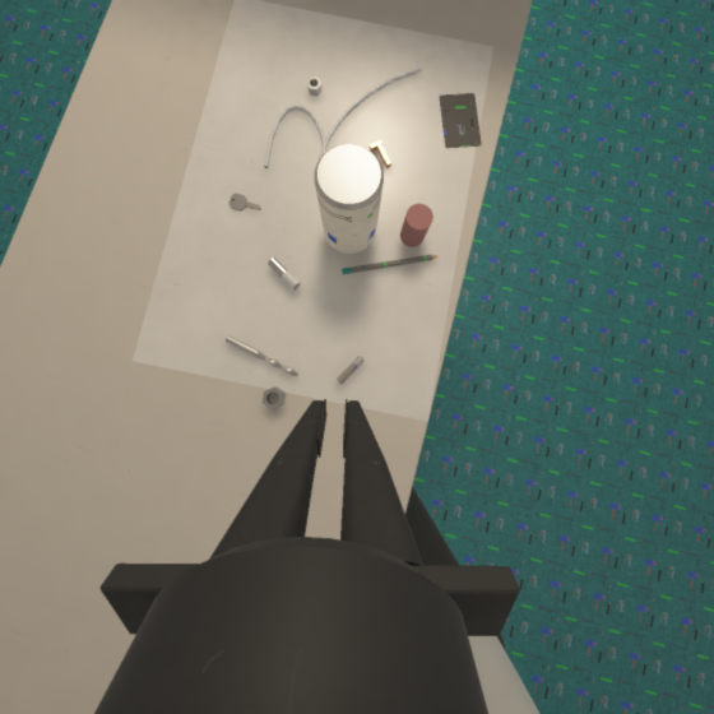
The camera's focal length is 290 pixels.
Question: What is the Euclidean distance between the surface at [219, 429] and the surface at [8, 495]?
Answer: 277 millimetres.

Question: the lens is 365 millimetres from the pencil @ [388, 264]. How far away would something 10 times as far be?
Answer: 3650 millimetres.

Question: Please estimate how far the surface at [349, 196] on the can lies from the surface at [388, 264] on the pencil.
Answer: 108 millimetres.

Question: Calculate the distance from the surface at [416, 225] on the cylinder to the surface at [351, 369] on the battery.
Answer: 183 millimetres.

